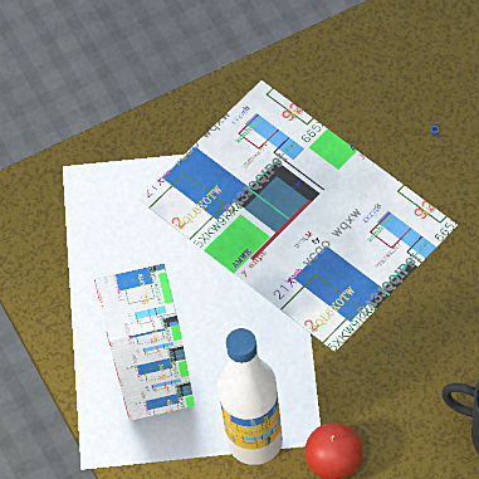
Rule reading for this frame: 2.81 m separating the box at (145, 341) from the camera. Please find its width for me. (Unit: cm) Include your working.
Depth: about 281.0 cm, as given
Endpoints: (111, 350), (180, 334)
Size in the image = sqrt((180 - 111)^2 + (350 - 334)^2) = 71 px
Focal length: about 2260 px
Actual size = depth * size in the image / focal length = 281.0 * 71 / 2260 = 8.8 cm
